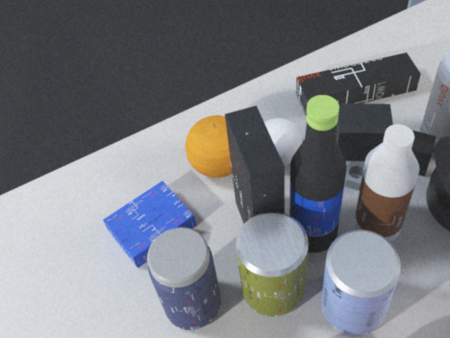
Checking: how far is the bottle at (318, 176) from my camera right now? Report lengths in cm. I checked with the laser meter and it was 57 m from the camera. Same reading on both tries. That 57 m doesn't fit this picture. I'd estimate 57.1 cm.
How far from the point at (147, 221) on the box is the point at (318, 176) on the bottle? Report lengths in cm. 23.9 cm
